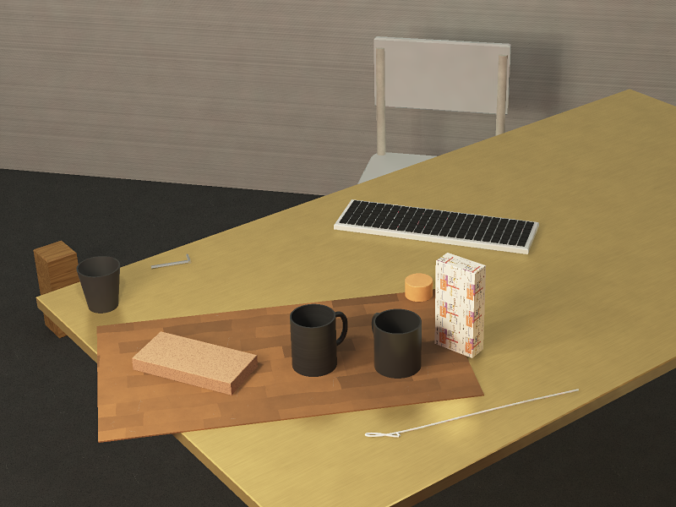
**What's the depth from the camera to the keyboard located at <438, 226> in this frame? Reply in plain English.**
Maybe 2.83 m.

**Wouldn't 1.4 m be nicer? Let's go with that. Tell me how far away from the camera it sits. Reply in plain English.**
2.83 m or so.

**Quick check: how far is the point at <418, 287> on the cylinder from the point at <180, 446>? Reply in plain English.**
It's about 1.28 m.

